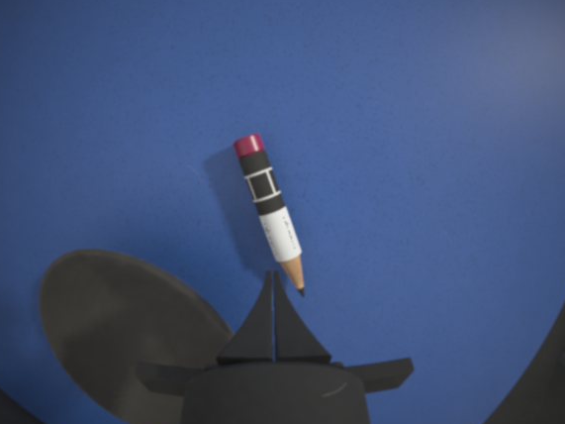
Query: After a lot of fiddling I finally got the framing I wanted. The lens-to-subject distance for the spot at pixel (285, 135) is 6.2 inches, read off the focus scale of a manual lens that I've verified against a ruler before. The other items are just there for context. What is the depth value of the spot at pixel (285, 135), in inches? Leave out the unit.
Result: 6.2
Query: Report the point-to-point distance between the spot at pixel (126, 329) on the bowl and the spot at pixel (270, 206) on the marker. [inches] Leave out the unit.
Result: 6.4
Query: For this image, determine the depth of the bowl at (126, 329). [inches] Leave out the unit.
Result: 7.4
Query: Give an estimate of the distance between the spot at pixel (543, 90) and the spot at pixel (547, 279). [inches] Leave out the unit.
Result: 6.6
